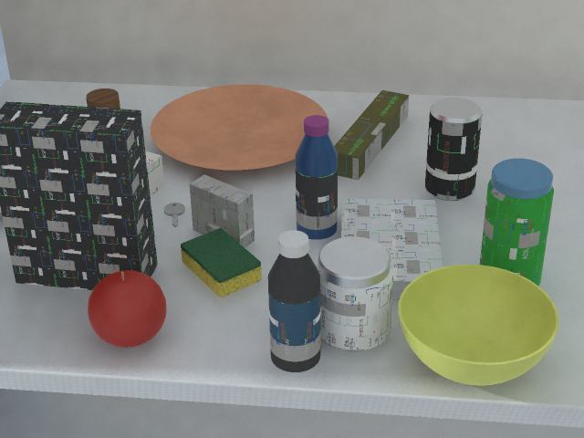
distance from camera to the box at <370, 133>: 144.1 cm
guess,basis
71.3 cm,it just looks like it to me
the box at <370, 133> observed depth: 144.1 cm
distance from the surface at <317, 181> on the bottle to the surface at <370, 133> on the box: 22.3 cm
